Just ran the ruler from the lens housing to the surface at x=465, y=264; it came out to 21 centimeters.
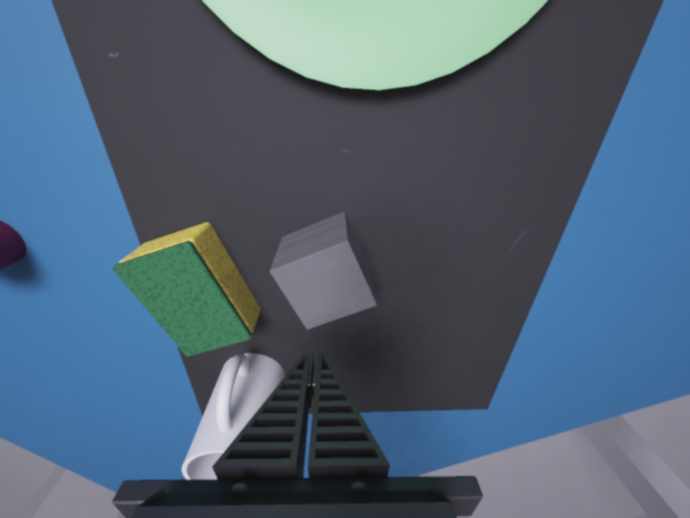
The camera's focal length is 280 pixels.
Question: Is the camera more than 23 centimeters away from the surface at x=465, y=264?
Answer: No

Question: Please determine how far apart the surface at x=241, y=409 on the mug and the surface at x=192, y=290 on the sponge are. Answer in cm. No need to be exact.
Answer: 10 centimeters

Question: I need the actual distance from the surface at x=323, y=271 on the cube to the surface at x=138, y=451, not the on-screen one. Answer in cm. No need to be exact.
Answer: 34 centimeters

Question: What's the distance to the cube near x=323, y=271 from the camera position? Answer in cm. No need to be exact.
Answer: 15 centimeters

